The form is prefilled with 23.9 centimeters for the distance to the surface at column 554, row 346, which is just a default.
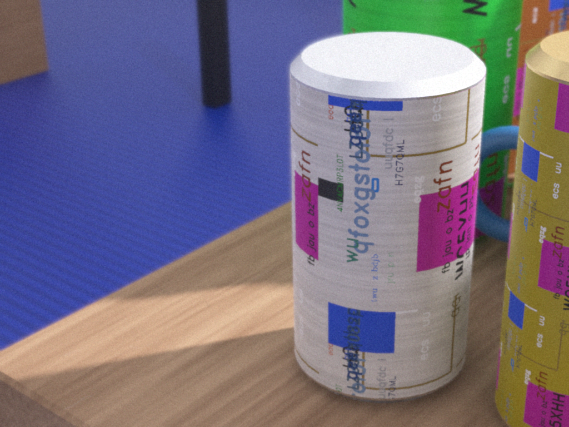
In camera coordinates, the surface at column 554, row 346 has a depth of 31.1 centimeters.
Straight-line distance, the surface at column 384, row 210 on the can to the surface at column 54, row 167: 205.8 centimeters.
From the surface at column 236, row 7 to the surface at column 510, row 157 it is 321.3 centimeters.
